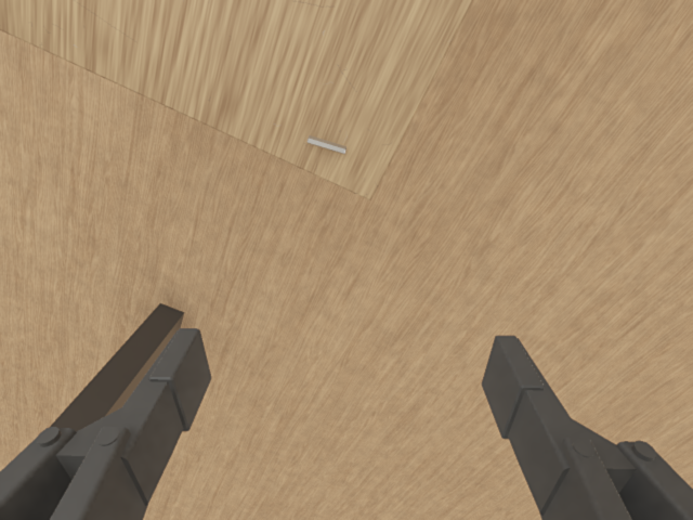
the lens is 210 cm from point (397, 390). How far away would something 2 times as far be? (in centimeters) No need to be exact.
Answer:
420
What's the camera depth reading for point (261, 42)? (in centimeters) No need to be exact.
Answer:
38
